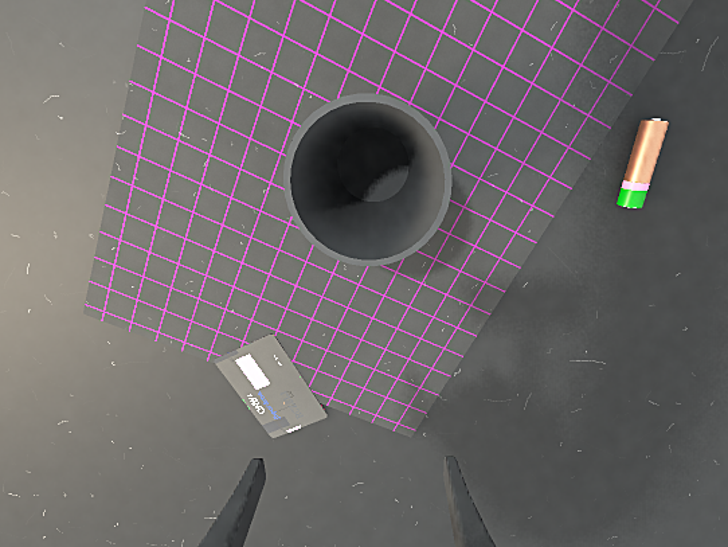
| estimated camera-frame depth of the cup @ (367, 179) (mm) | 254 |
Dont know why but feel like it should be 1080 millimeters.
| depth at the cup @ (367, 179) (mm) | 254 |
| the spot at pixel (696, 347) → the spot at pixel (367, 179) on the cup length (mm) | 276 |
